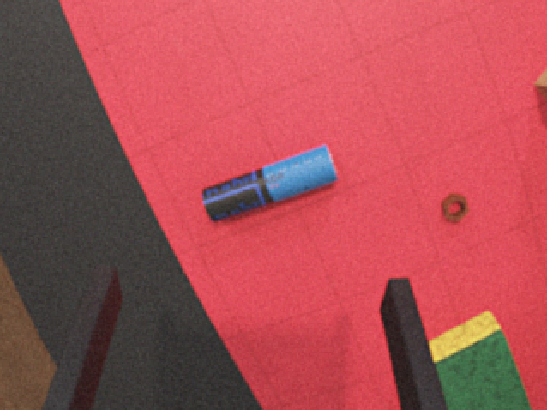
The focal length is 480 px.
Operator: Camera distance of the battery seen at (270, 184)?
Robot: 223 mm.
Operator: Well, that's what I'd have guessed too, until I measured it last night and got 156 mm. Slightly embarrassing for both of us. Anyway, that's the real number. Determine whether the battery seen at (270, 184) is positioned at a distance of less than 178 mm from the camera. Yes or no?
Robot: Yes.
